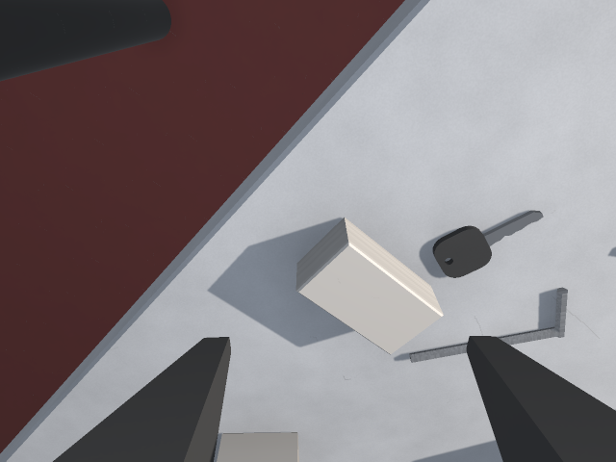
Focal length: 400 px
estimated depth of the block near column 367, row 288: 170 millimeters
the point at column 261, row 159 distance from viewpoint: 1019 millimeters
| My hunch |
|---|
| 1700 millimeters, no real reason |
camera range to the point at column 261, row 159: 1019 millimeters
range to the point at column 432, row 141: 162 millimeters
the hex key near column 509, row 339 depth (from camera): 211 millimeters
